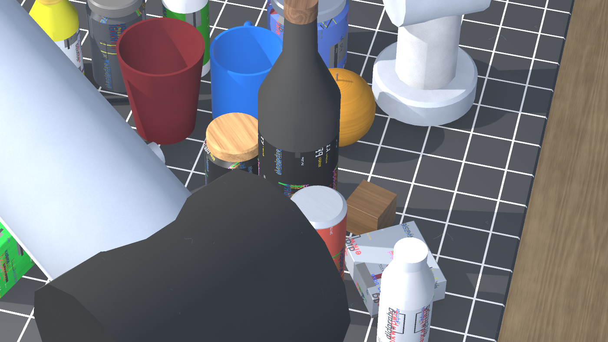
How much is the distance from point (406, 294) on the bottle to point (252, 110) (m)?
A straight line from point (406, 294) on the bottle to point (252, 110) would be 0.33 metres long.
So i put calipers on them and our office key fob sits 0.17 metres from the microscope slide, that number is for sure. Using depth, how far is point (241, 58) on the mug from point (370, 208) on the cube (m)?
The 3D distance between point (241, 58) on the mug and point (370, 208) on the cube comes to 0.25 metres.
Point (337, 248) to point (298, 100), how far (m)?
In the real scene, point (337, 248) and point (298, 100) are separated by 0.14 metres, point to point.
